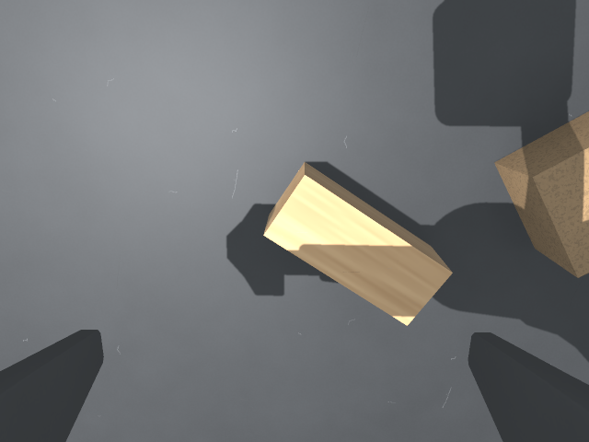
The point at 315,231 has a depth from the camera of 16.3 cm.
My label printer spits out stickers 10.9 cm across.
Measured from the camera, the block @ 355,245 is 16.4 cm away.
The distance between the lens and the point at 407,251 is 16.5 cm.
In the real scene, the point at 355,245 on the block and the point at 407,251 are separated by 2 cm, point to point.
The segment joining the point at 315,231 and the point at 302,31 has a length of 8 cm.
